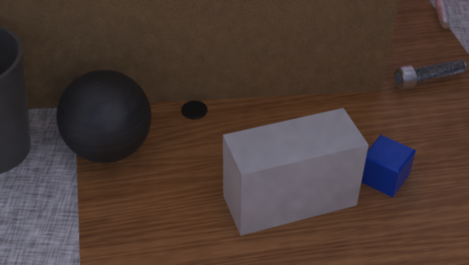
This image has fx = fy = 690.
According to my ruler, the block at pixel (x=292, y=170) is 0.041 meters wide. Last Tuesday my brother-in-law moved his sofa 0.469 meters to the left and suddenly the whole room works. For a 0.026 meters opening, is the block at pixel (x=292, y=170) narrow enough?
Nope.

